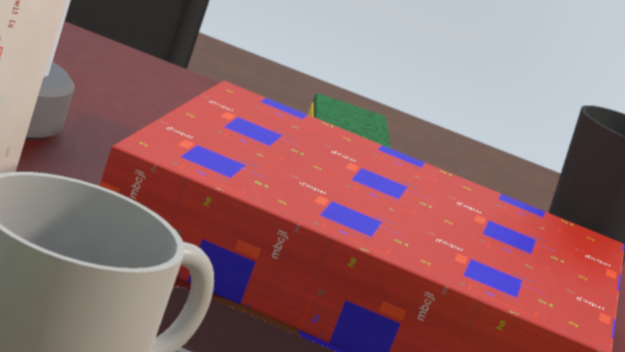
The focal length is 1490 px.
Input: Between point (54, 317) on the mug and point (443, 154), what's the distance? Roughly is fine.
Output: 4.41 m.
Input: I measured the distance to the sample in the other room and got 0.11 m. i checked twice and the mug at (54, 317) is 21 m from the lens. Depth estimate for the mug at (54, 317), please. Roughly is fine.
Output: I think there's been a mix-up: it looks like 0.56 m, not 21 m.
